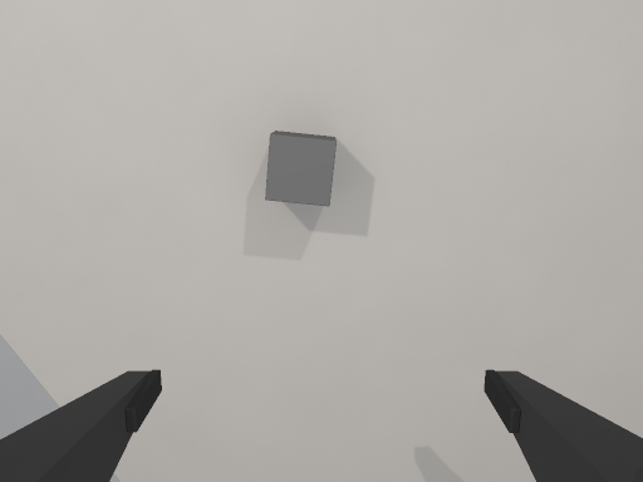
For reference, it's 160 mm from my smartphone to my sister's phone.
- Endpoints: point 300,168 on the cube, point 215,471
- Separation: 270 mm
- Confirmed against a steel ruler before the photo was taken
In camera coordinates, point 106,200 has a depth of 363 mm.
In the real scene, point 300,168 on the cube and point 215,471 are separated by 270 mm, point to point.
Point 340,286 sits 381 mm from the camera.
